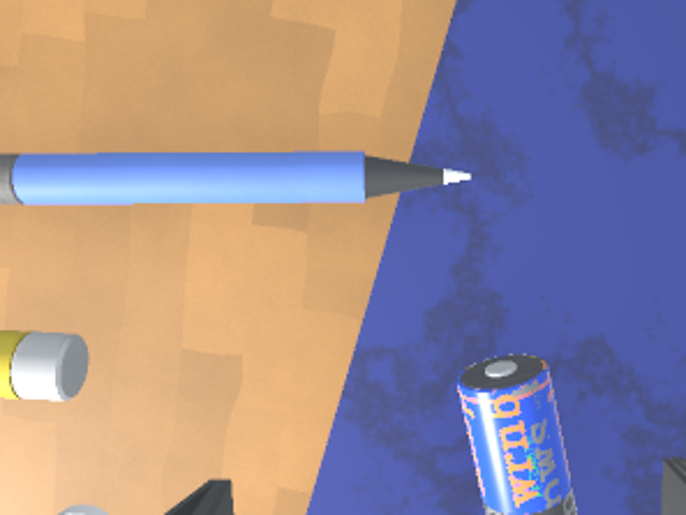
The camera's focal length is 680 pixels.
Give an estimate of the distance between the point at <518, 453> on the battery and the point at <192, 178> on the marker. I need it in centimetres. 11.4 cm
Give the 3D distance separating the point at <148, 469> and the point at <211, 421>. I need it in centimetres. 2.5 cm
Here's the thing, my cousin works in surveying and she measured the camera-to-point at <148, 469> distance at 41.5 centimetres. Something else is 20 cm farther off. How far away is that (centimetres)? 61.5 cm
